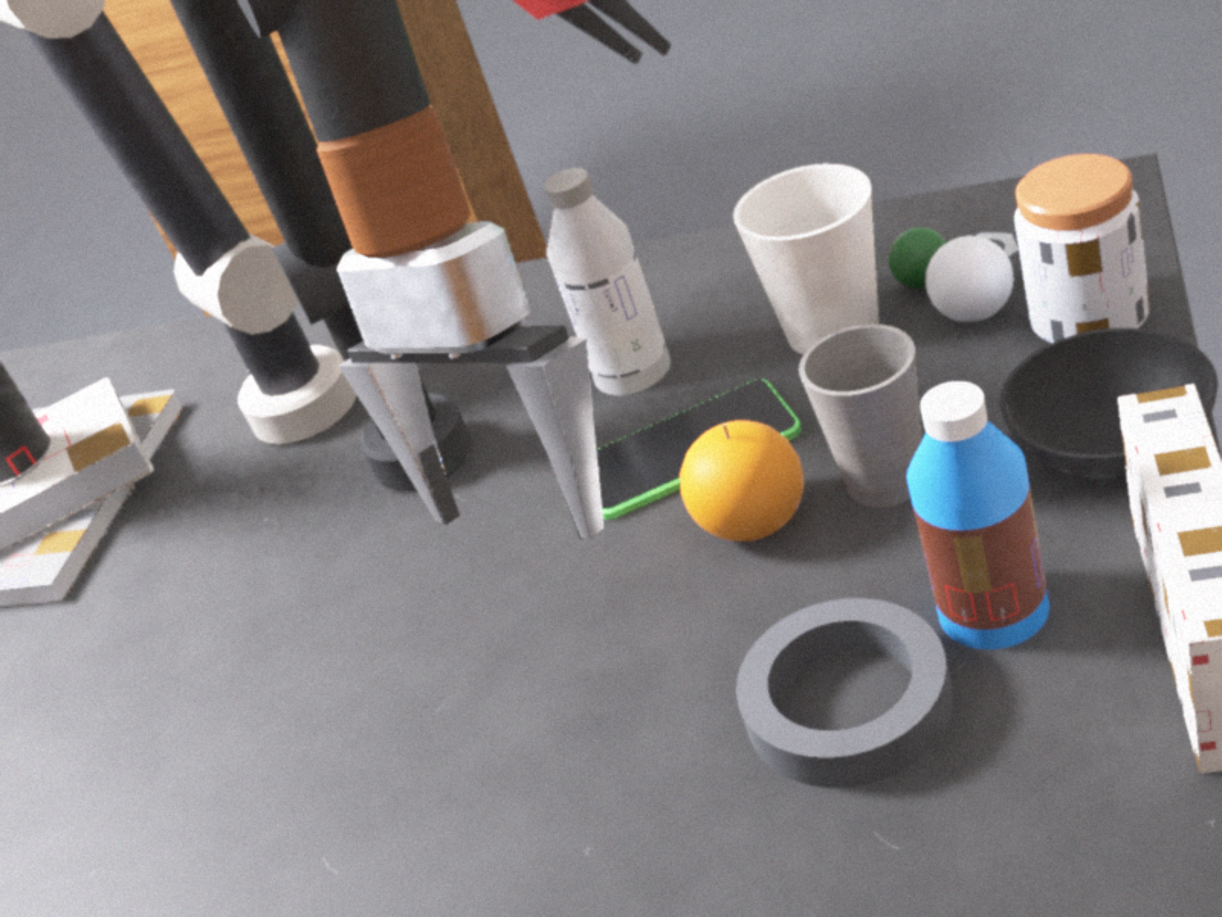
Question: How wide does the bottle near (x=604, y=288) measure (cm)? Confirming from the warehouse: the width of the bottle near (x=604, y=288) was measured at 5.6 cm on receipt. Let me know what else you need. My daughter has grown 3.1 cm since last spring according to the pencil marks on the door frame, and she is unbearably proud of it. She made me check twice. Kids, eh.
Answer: 5.6 cm

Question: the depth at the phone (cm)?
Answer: 103.5 cm

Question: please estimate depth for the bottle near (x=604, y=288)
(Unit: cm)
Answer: 105.4 cm

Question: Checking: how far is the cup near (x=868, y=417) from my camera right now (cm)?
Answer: 88.3 cm

